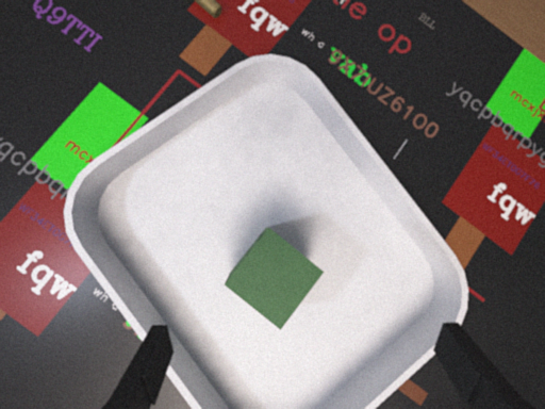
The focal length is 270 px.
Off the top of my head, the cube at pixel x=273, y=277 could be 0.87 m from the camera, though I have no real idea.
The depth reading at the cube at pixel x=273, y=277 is 0.203 m.
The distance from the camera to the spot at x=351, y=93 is 0.281 m.
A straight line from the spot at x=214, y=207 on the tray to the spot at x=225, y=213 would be 0.012 m long.
